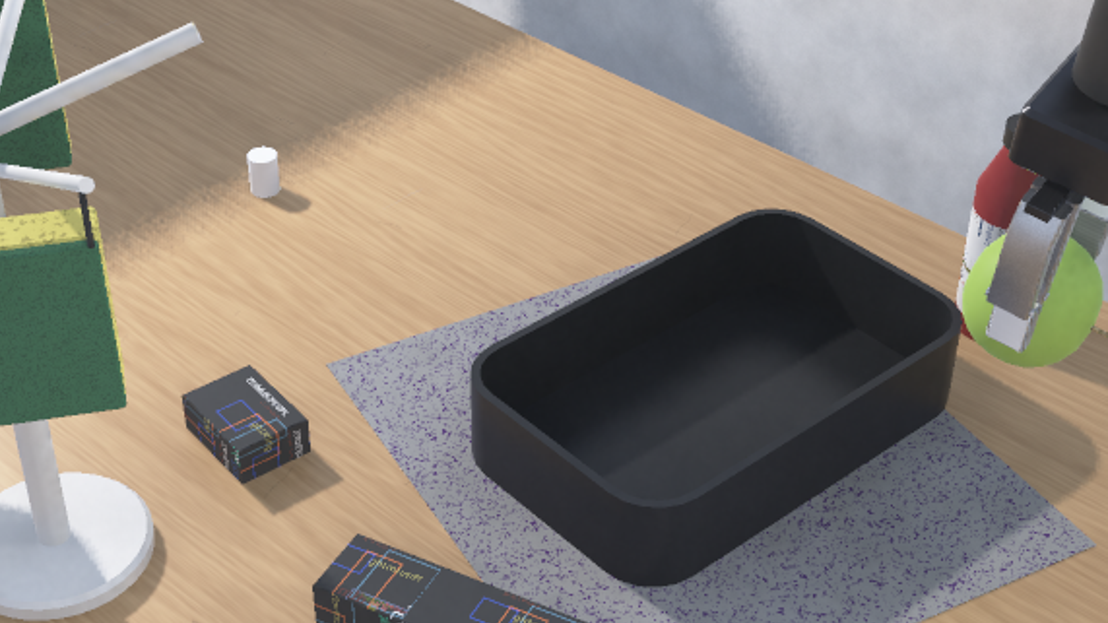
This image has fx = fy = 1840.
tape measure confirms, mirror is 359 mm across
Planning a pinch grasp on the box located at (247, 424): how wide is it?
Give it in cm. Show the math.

Depth ≈ 110.8 cm
Opposite edges: (208, 383), (285, 463)
Apparent size = √((285 − 208)² + (463 − 383)²) = 111 px
Actual size = depth × apparent size ÷ focal length = 110.8 × 111 ÷ 1840 = 6.7 cm
